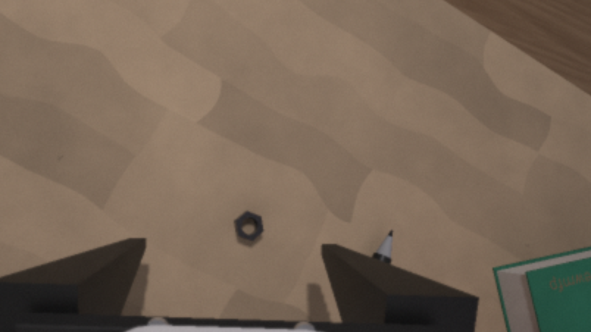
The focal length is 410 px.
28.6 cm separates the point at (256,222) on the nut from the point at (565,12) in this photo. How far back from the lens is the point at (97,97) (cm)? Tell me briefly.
22 cm.

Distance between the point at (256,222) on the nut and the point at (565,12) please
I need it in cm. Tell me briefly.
28.6 cm

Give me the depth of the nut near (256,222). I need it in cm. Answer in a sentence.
It's 23.5 cm away.

